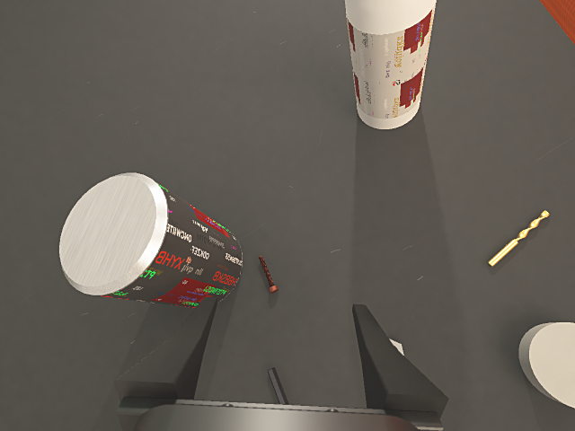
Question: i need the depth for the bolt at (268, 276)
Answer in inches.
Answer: Maybe 9.8 in.

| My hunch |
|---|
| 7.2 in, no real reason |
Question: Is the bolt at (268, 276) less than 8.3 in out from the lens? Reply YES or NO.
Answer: NO

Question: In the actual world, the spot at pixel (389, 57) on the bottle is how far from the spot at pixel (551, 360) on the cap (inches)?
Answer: About 8 in, straight-line.

